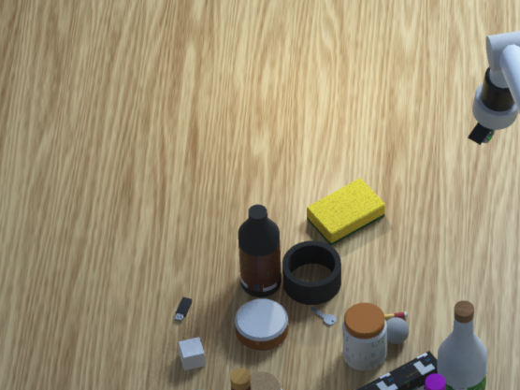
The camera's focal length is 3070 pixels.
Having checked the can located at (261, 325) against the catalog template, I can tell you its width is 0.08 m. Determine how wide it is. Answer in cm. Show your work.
Physical span = 8.0 cm, as given
There's nothing to calculate: the width is 8.0 cm.
